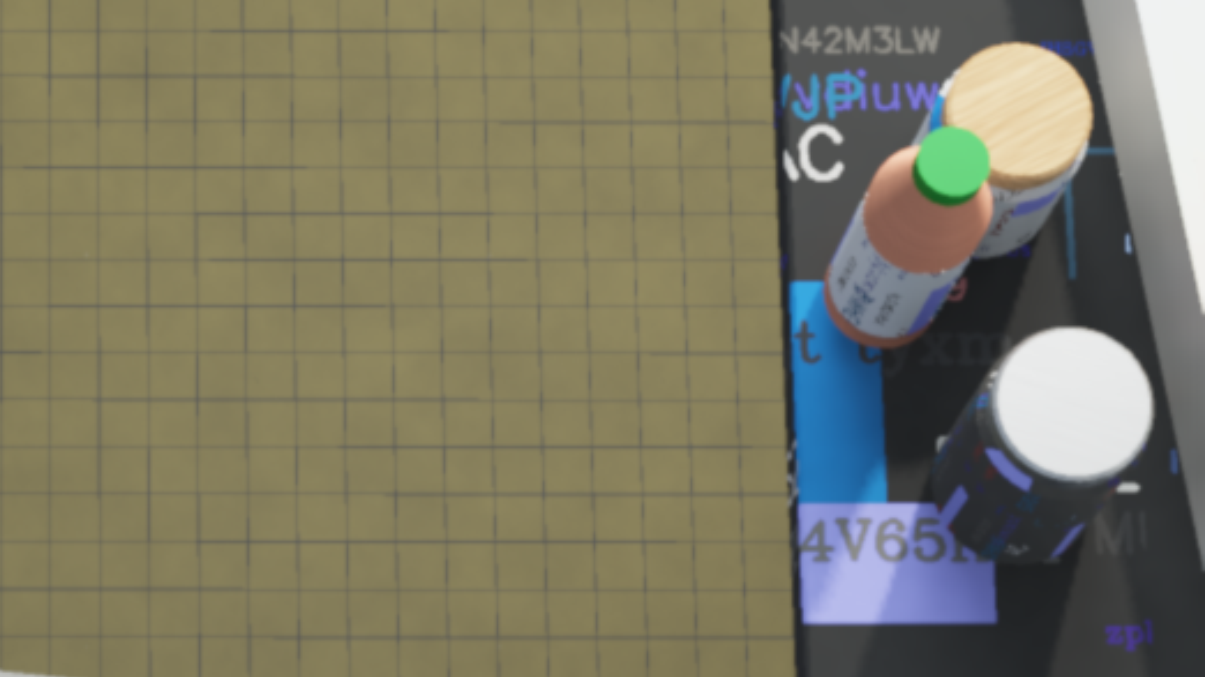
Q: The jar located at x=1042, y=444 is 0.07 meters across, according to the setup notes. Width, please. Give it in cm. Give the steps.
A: Real size = 7.0 cm (your figure)
Answer: 7.0 cm
